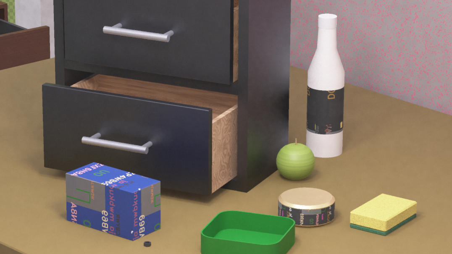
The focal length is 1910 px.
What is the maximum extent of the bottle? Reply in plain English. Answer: The true length of the bottle, not its pixel size, is 0.24 metres.
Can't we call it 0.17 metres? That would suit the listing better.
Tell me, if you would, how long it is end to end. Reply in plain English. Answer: The true length of the bottle, not its pixel size, is 0.24 metres.
